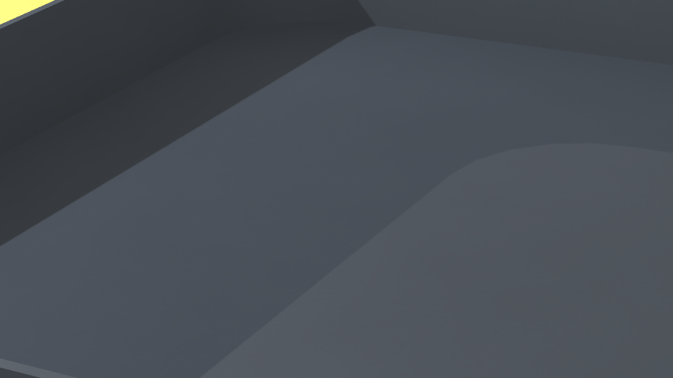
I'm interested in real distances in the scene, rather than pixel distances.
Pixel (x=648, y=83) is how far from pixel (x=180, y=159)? 4.4 inches
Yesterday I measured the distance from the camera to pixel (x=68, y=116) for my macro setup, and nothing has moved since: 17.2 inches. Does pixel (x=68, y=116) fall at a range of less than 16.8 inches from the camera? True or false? False
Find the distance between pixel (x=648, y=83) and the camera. 17.4 inches
